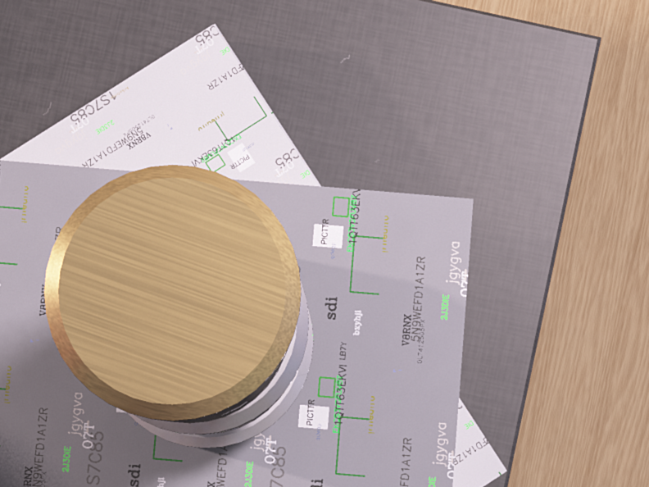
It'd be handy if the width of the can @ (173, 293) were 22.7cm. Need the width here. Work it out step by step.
Distance from the camera: about 42.3 cm
Edge pixels: (49, 260), (296, 325)
Apparent size = sqrt((296 - 49)^2 + (325 - 260)^2) = 255 px
Focal length: about 1650 px
True size = distance from the camera * apparent size / focal length = 42.3 * 255 / 1650 = 6.5 cm
